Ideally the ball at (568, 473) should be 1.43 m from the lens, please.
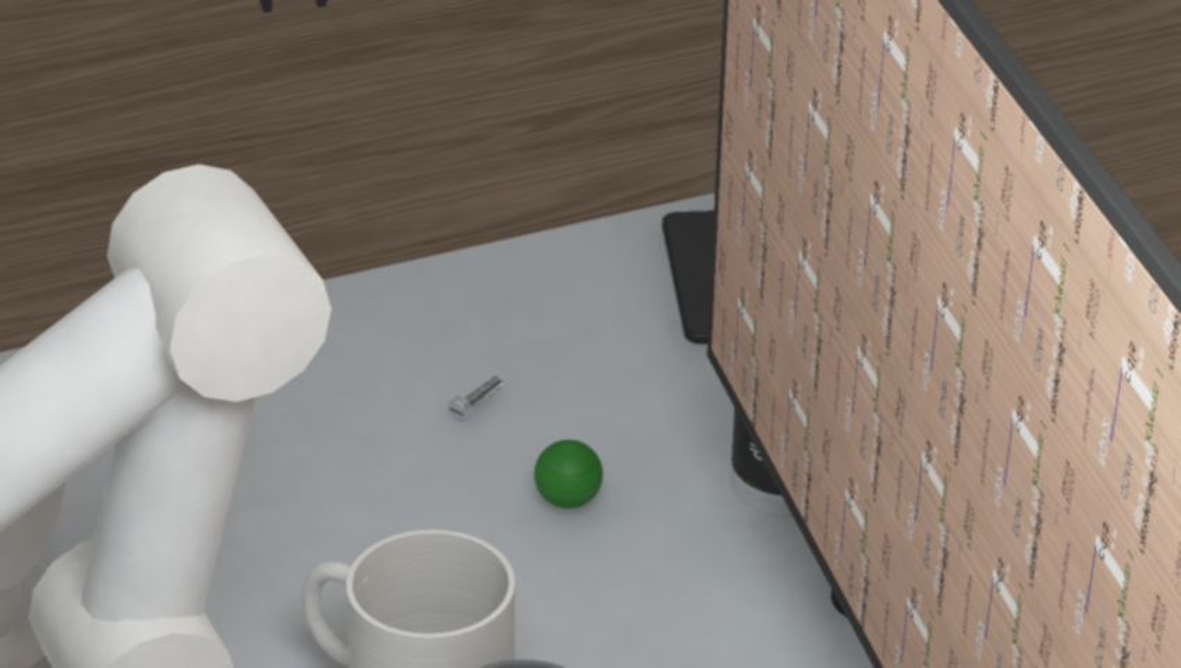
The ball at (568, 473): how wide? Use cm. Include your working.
Distance ≈ 169.5 cm
Opposite edges: (534, 474), (602, 474)
Size in the image = 602 - 534 = 68 px
Focal length ≈ 2980 px
Real size = distance × size in the image / focal length = 169.5 × 68 / 2980 = 3.9 cm
